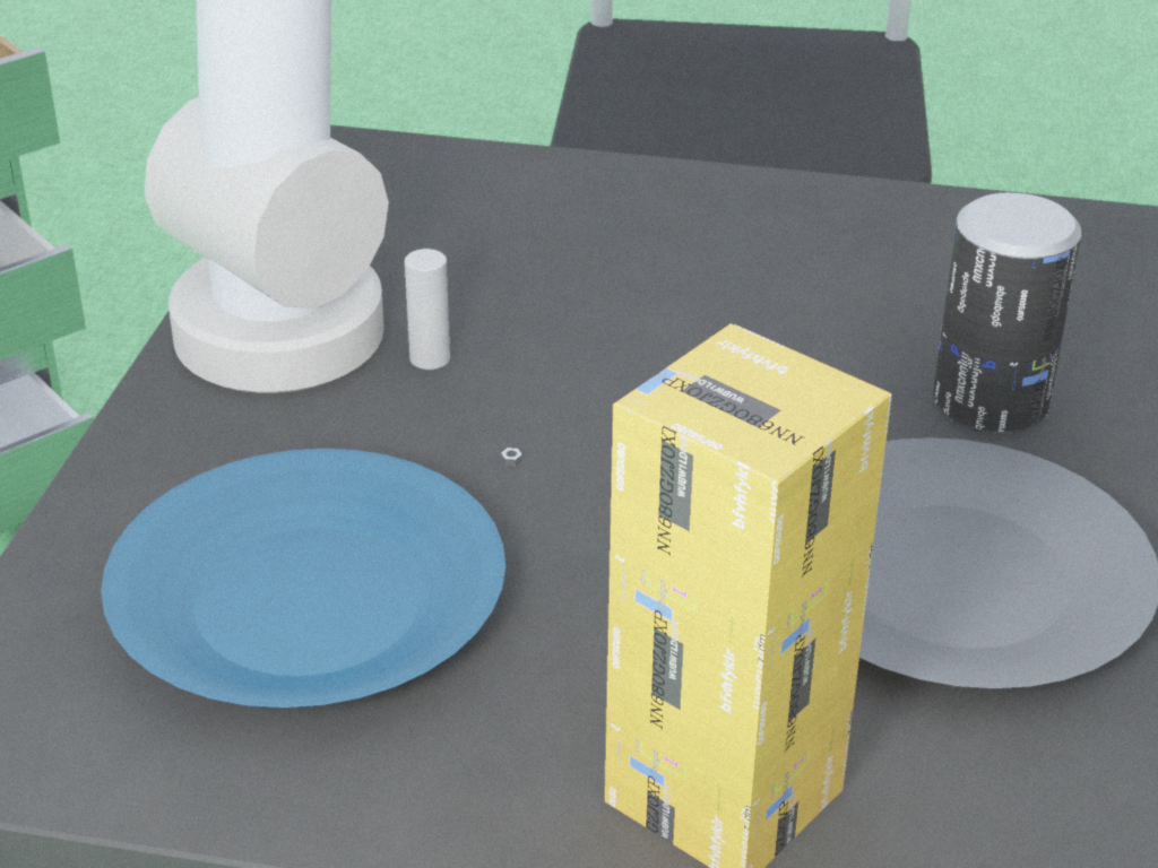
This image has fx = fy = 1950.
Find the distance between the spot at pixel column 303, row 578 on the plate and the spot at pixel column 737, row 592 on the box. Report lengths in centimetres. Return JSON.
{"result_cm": 31.4}

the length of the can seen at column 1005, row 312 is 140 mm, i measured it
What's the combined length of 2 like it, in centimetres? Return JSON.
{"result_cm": 28}

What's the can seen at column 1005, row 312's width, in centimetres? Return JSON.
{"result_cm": 6.8}

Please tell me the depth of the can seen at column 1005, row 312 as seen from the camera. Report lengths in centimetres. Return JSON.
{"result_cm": 109.8}

